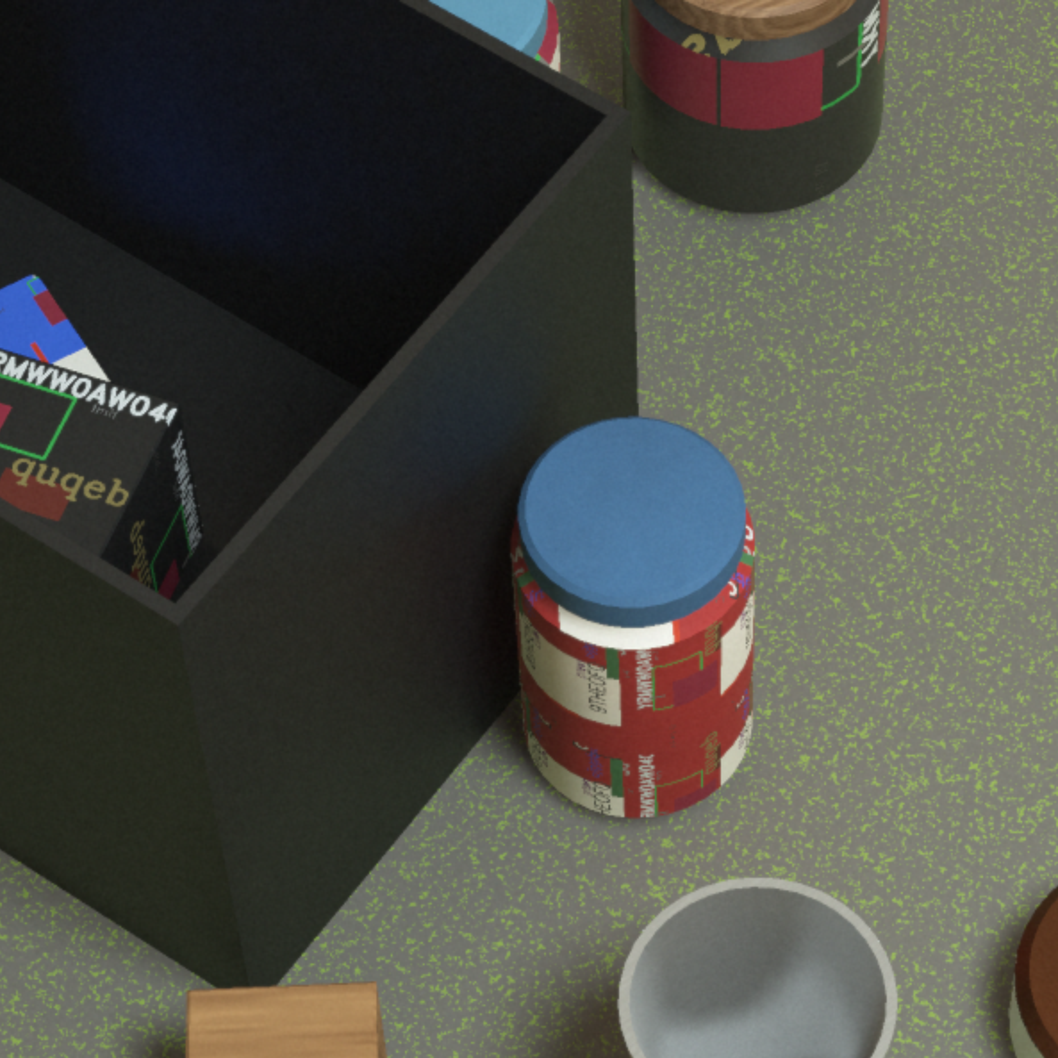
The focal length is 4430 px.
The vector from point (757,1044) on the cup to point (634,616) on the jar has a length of 0.14 meters.
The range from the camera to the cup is 1.29 meters.
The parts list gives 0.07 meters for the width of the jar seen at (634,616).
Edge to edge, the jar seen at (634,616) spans 0.07 meters.
